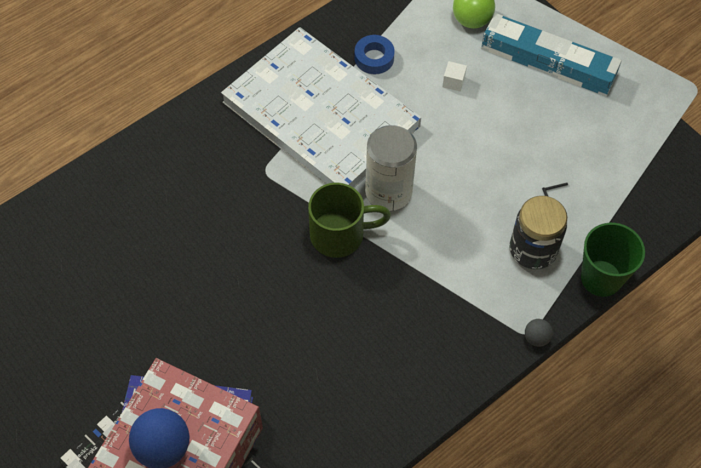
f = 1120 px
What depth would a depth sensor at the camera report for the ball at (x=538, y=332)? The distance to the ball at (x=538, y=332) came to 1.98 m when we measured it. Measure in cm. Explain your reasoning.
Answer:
Depth ≈ 198.0 cm, as given
There's nothing to calculate: the depth is 198.0 cm.
